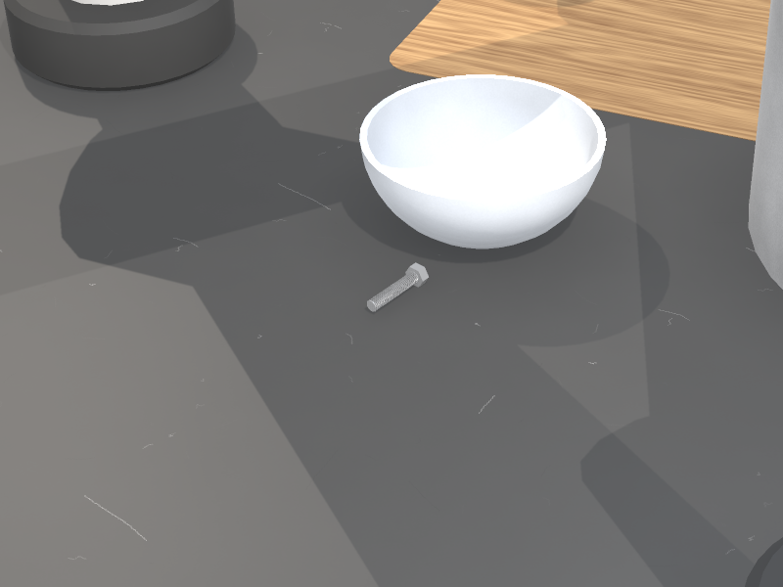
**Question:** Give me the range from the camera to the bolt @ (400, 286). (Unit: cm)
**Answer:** About 60 centimetres.

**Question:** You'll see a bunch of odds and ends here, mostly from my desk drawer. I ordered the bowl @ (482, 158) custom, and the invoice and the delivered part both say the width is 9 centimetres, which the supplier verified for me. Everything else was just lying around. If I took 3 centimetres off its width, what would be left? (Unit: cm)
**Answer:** 6 centimetres.

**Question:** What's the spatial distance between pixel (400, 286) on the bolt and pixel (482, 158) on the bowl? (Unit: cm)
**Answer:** About 9 centimetres.

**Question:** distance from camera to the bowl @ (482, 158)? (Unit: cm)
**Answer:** About 66 centimetres.

